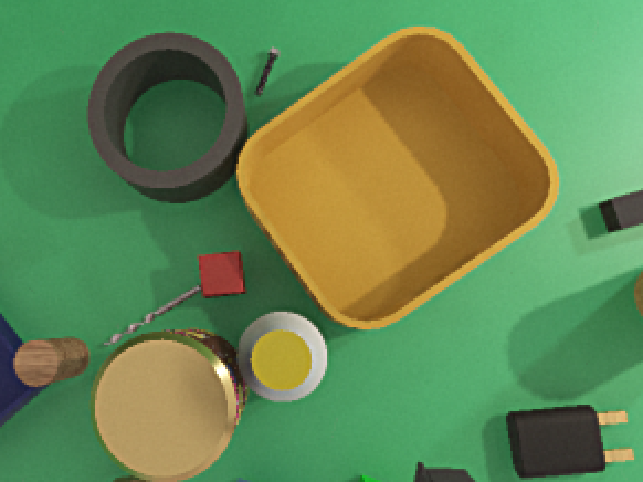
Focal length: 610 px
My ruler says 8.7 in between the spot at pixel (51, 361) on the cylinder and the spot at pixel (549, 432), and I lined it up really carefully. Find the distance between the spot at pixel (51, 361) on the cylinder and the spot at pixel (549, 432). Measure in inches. 8.7
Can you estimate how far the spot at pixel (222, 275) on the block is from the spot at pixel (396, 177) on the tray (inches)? 3.8
